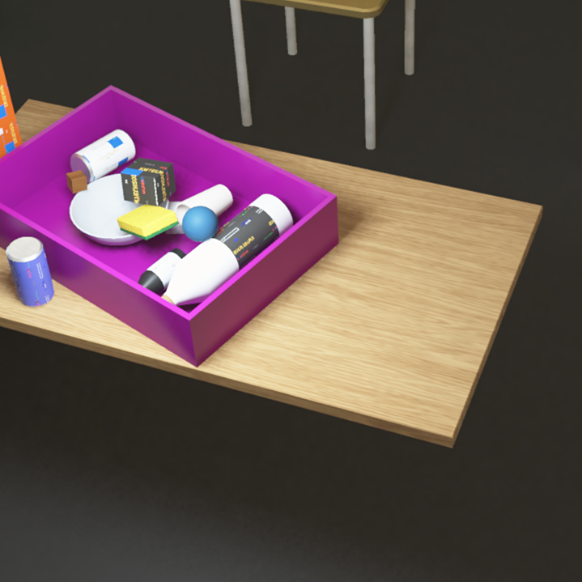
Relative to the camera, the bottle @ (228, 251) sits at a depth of 7.6 ft.
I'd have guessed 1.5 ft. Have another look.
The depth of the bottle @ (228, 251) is 7.6 ft.
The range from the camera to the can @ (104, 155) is 8.2 ft.
